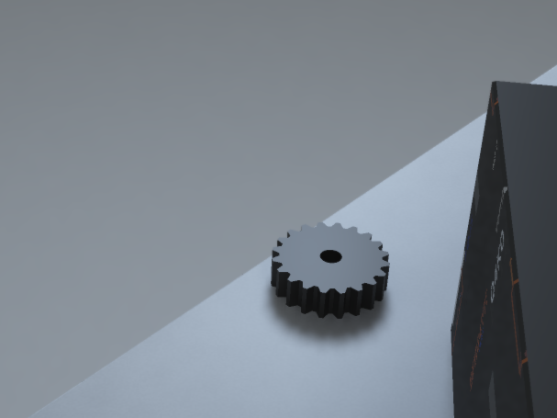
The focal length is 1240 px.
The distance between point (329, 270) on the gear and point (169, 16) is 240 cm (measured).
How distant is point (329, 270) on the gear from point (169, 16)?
That's given as 240 cm.
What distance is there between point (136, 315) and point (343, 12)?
I get 114.9 cm.
